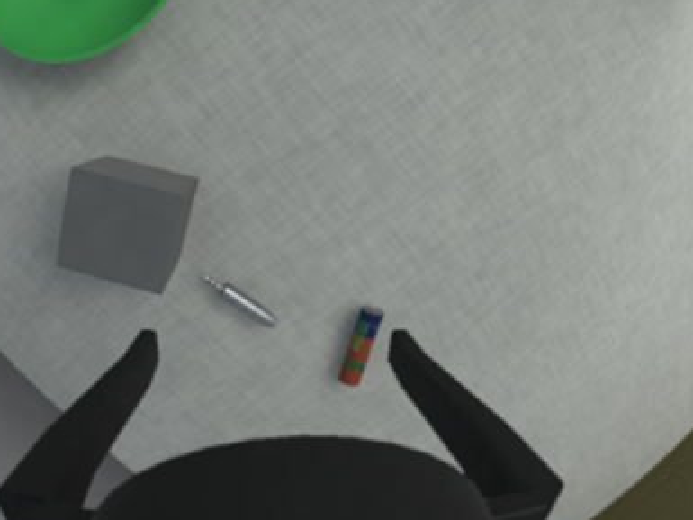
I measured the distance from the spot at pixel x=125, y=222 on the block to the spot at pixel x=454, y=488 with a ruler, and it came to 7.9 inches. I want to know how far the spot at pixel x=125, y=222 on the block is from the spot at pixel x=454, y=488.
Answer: 7.9 inches
